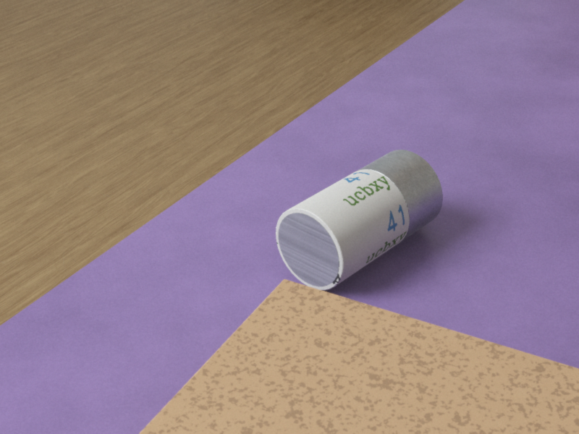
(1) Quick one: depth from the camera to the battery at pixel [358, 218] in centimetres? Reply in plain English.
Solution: 26.6 centimeters.
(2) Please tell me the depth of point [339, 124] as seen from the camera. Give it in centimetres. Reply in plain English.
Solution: It's 37.1 centimeters away.
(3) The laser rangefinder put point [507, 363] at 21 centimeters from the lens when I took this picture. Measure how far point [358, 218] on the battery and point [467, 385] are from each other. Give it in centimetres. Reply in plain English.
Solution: Straight line: 7.5 centimeters.
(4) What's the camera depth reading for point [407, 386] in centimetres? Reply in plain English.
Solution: It's 20.3 centimeters away.
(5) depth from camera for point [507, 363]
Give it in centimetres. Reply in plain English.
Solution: The depth is 21 centimeters.
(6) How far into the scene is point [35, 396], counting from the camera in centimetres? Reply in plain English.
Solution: That's 23.5 centimeters.
